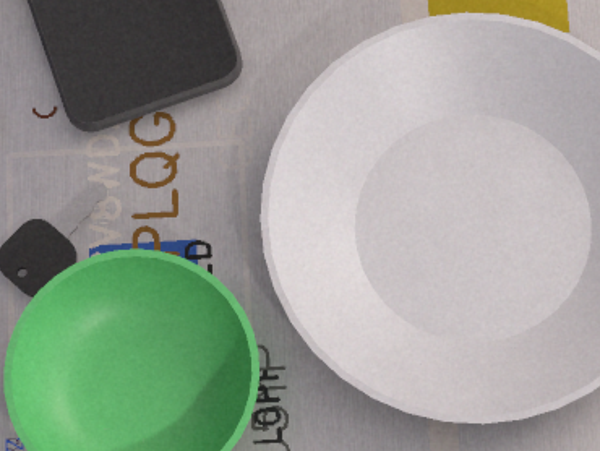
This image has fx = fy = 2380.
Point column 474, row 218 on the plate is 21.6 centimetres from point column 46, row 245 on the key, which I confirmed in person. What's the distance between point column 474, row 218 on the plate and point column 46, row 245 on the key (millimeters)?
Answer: 216 mm
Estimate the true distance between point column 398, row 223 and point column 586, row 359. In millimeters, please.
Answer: Straight line: 119 mm.
